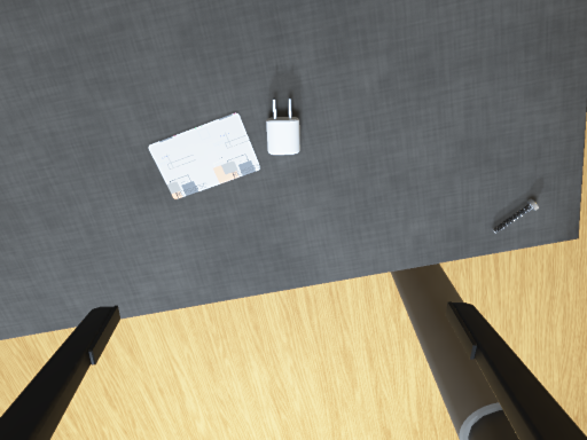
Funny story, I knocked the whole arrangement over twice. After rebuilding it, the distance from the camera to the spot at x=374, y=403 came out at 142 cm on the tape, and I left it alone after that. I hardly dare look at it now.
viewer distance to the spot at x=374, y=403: 142 cm
